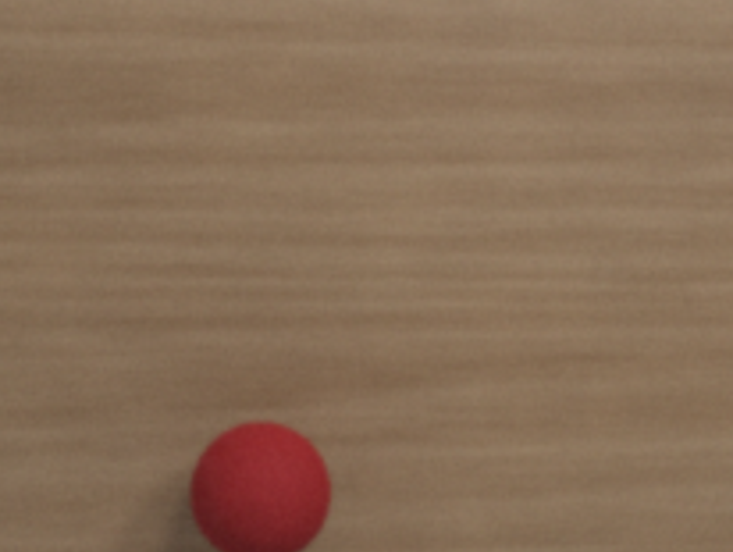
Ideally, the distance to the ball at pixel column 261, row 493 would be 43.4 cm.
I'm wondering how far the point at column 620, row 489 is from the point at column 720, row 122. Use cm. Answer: 12.3 cm.
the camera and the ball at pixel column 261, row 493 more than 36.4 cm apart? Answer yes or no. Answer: No.
